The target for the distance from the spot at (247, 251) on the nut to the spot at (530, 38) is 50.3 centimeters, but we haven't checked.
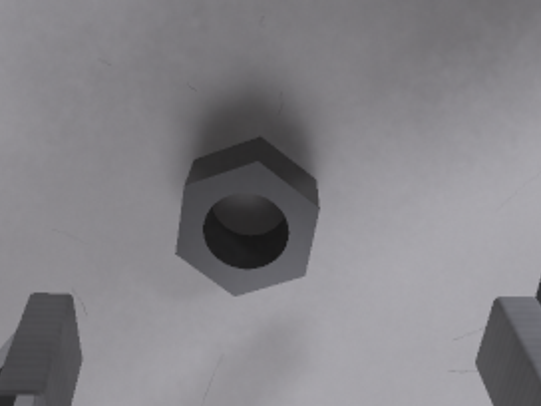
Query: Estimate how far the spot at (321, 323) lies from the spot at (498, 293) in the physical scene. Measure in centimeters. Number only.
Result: 4.8
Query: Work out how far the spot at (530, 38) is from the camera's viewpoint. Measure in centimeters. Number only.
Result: 14.5
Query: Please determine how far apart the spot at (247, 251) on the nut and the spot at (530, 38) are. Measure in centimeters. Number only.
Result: 8.4
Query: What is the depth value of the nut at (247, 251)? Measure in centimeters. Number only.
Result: 16.1
